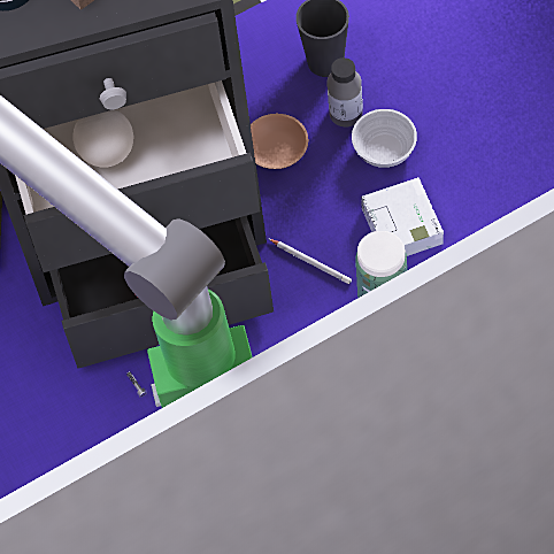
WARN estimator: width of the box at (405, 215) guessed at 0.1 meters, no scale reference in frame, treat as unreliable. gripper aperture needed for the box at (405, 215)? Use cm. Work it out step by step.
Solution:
Depth ≈ 244.9 cm
Endpoints: (371, 230), (432, 210)
Size in pixels = √((432 - 371)² + (230 - 210)²) = 64 px
Focal length ≈ 1970 px
Physical size = depth × size in pixels / focal length = 244.9 × 64 / 1970 = 8.0 cm
